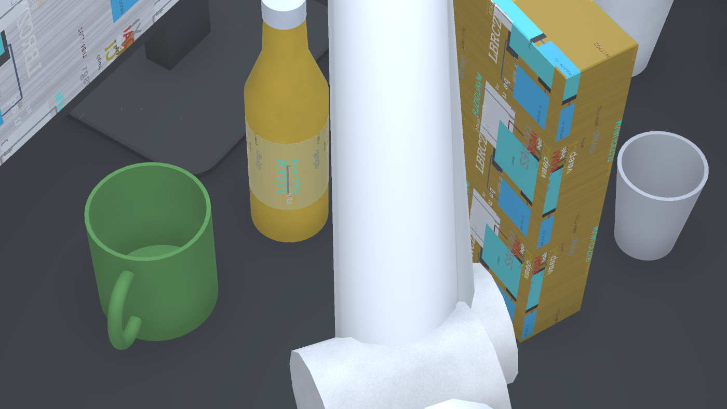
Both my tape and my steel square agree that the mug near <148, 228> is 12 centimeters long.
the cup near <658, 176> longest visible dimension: 9 centimeters.
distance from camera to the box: 92 centimeters.
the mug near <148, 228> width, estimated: 8 centimeters.
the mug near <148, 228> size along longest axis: 12 centimeters.
